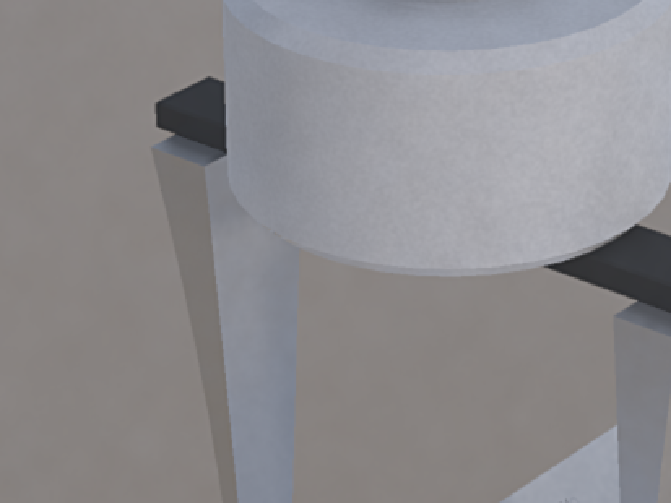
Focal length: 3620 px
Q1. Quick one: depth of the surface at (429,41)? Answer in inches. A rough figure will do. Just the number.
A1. 25

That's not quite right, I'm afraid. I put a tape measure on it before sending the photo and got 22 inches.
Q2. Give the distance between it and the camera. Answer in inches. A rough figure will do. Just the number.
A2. 22

